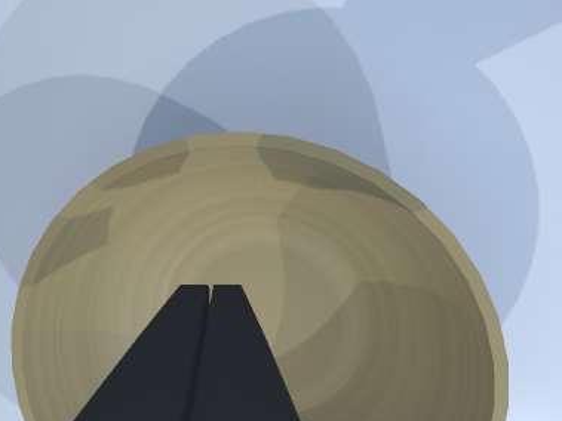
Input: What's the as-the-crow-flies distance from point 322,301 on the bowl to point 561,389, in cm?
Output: 7.6
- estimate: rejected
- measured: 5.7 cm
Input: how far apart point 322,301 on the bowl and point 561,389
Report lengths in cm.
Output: 5.7
